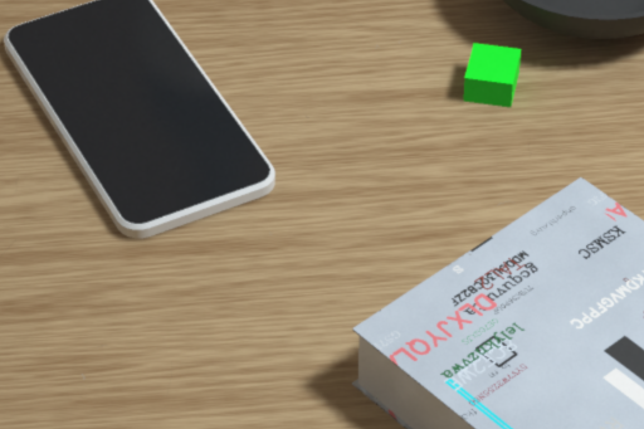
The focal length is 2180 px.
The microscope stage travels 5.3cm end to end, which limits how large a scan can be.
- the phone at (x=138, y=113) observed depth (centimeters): 96.6
